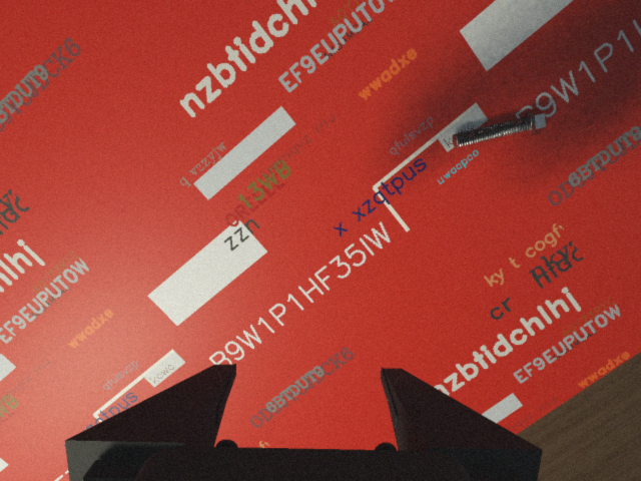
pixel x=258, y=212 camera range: 23.2 centimeters.
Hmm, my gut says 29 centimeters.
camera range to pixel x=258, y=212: 23.2 centimeters.
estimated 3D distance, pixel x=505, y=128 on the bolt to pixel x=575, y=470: 153.1 centimeters.
